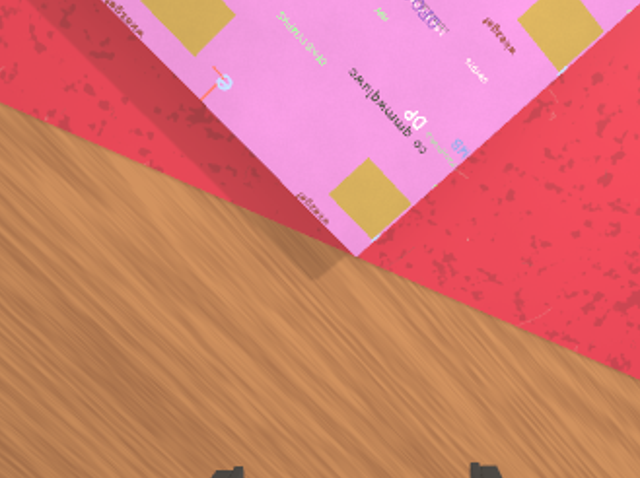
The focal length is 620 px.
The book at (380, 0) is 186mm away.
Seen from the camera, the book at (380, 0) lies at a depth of 186mm.
